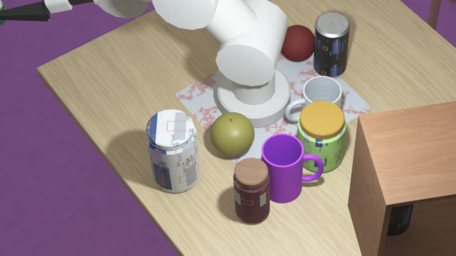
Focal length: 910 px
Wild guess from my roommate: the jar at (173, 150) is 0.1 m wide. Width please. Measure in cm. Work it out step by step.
Depth: about 157.7 cm
Opposite edges: (148, 155), (197, 146)
Size in pixels = sqrt((197 - 148)^2 + (155 - 146)^2) = 50 px
Real size = depth * size in pixels / focal length = 157.7 * 50 / 910 = 8.7 cm
